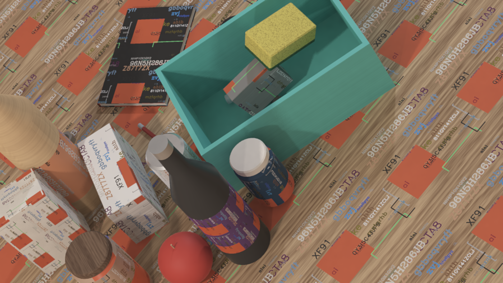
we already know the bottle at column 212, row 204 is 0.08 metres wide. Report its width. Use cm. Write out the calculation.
True size = 8.0 cm, as given
There's nothing to calculate: the width is 8.0 cm.
